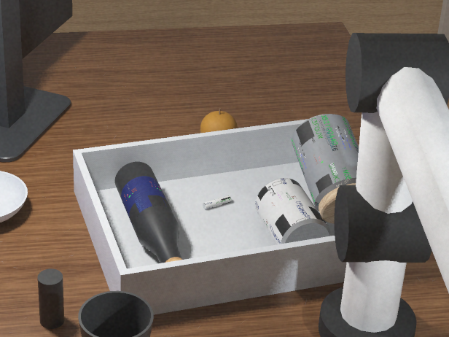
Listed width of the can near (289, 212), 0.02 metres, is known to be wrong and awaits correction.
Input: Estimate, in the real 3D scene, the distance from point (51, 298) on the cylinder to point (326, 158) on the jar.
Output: 0.42 metres.
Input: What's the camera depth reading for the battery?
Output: 1.59 metres.
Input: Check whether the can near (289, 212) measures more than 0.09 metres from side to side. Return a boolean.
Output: False
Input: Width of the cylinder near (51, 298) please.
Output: 0.03 metres.
